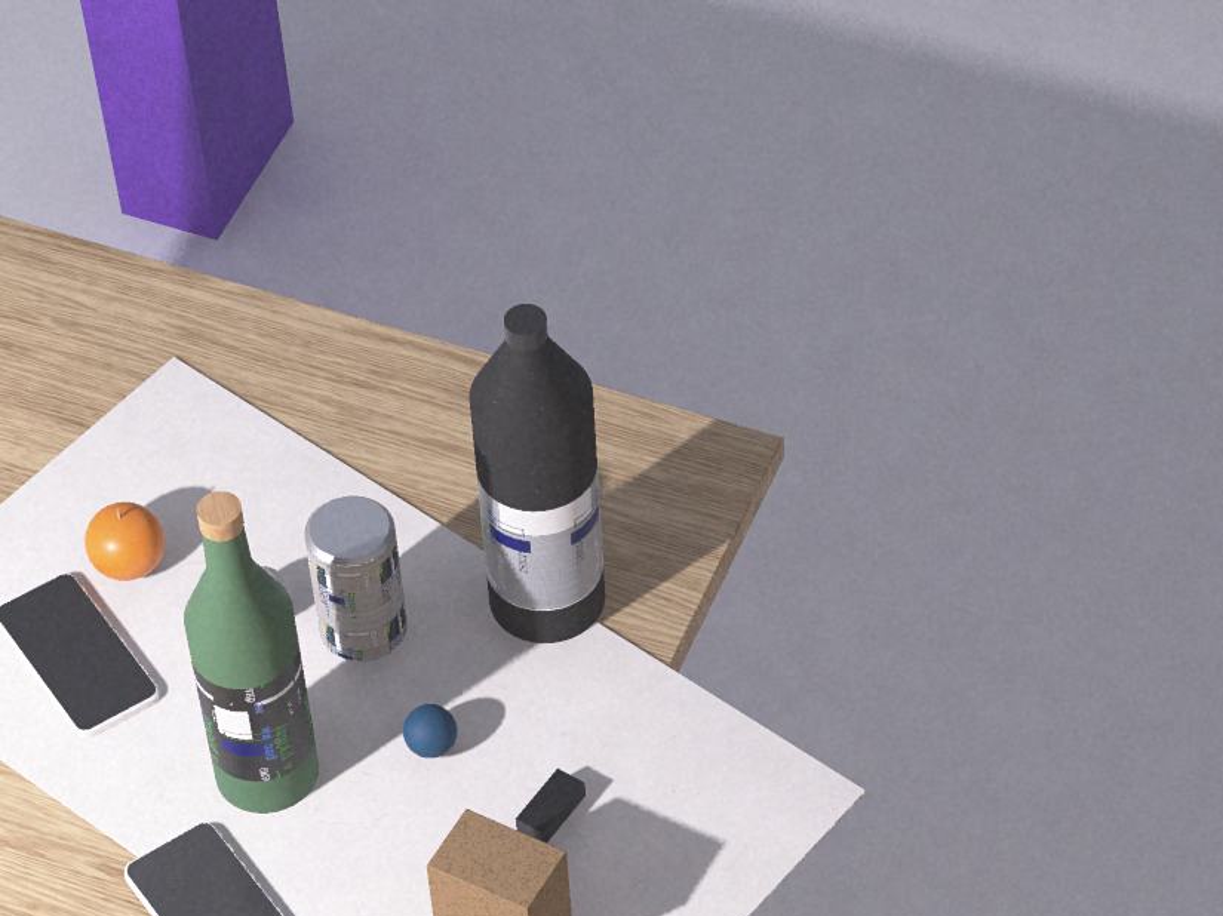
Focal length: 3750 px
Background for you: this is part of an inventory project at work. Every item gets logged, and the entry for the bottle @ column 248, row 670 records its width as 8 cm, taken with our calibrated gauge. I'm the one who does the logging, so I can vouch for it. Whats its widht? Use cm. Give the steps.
Real span: about 8.0 cm (your figure)
Answer: 8.0 cm
